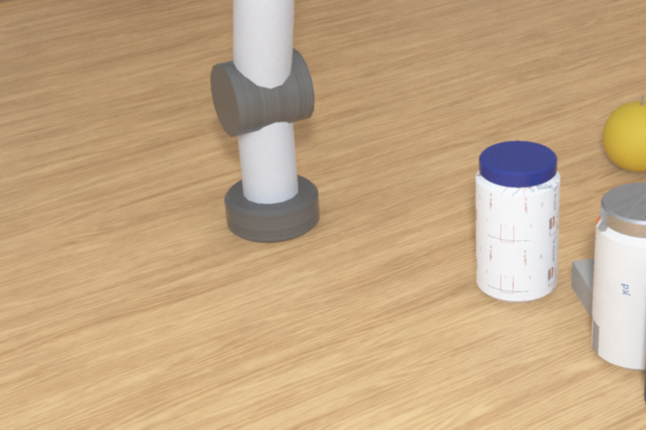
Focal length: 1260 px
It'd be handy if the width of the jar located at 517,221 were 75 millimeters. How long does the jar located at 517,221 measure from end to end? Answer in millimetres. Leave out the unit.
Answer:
142
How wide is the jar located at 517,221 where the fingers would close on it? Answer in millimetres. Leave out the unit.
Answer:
71
